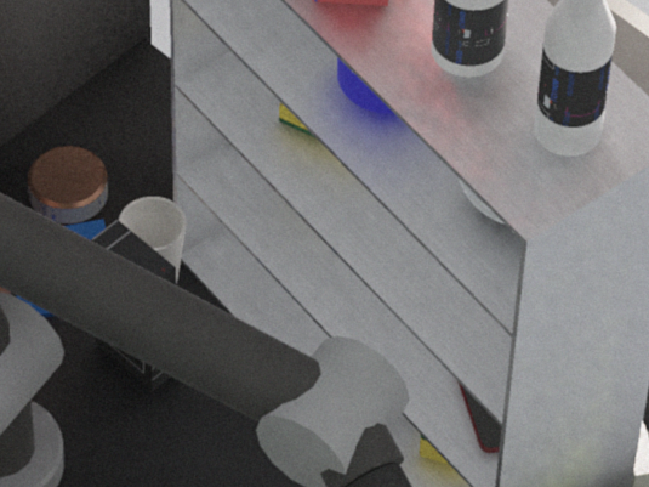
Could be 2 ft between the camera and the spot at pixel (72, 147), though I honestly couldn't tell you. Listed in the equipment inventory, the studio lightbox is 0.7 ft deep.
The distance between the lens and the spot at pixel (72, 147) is 12 ft.
